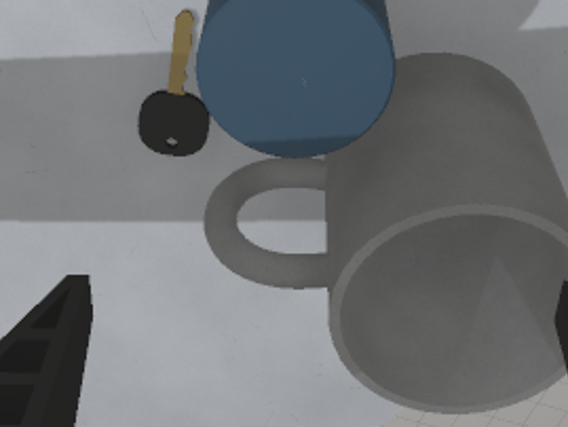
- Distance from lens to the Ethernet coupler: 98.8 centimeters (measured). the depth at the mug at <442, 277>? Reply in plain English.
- Depth: 32.7 centimeters.
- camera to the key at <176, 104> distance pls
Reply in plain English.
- 32.1 centimeters.
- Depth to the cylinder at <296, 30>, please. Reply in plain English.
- Estimated at 23.4 centimeters.
